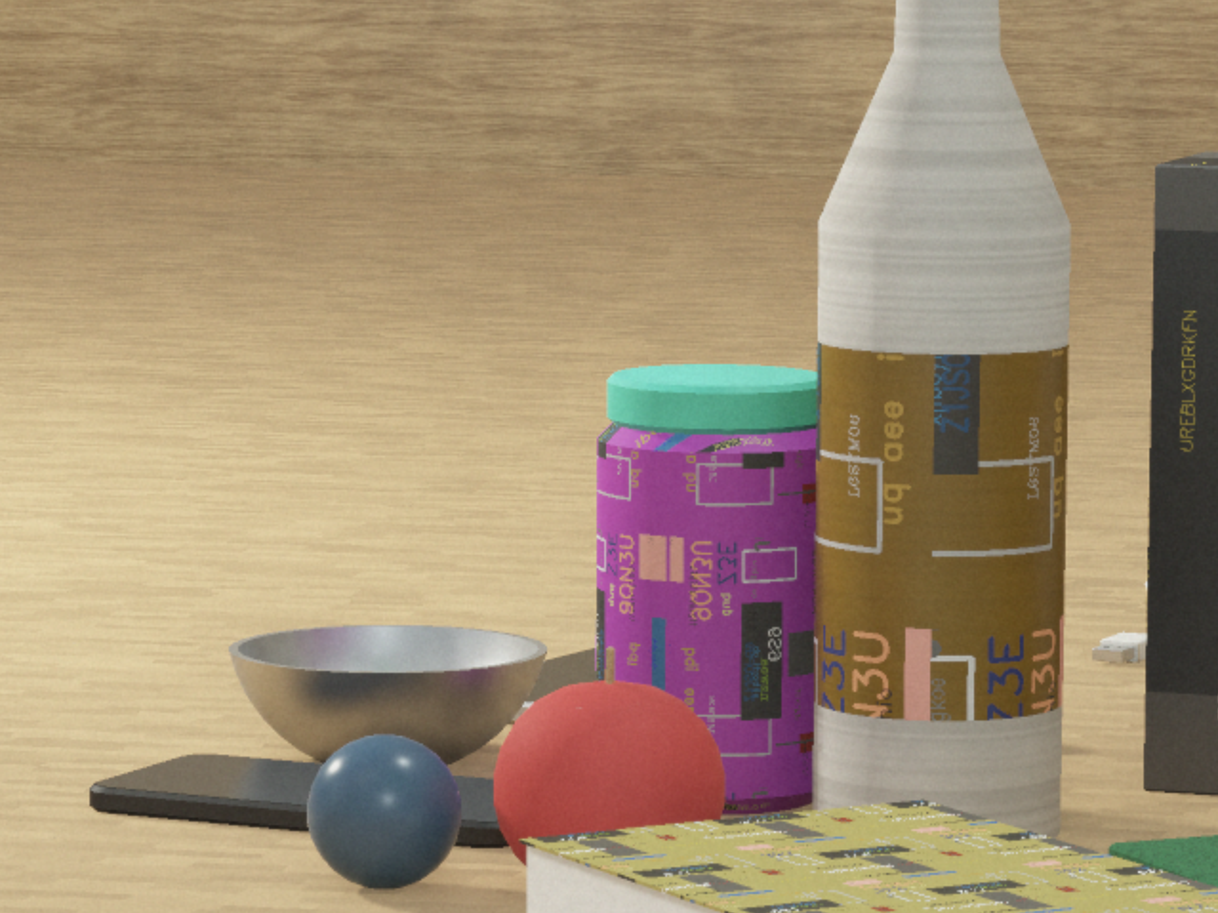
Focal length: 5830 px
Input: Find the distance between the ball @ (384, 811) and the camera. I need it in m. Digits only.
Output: 1.66
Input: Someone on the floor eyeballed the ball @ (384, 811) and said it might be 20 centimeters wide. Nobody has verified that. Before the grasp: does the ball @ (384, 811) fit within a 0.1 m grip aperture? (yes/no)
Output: yes
